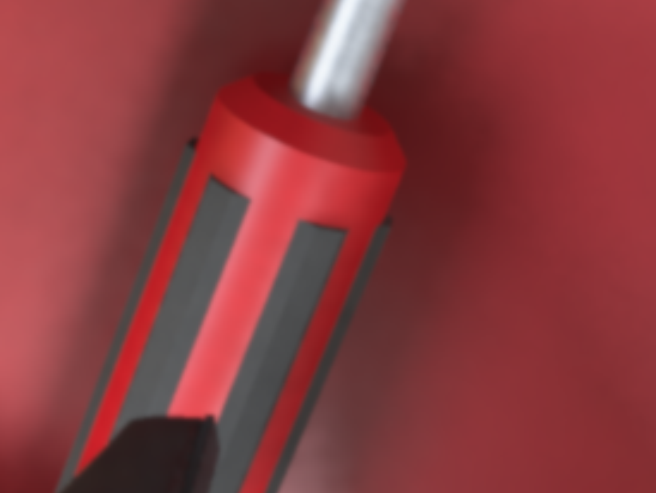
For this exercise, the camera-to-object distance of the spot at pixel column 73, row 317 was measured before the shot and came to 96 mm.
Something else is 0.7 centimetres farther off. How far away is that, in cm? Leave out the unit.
10.3
